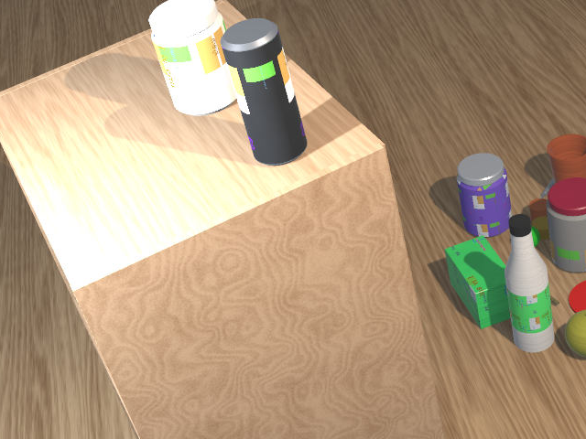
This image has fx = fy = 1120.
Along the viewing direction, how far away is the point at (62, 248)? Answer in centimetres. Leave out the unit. 103.1
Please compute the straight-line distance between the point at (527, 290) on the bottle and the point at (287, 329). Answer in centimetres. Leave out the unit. 59.8
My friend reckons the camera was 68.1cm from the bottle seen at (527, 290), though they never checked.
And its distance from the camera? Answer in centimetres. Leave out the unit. 159.9
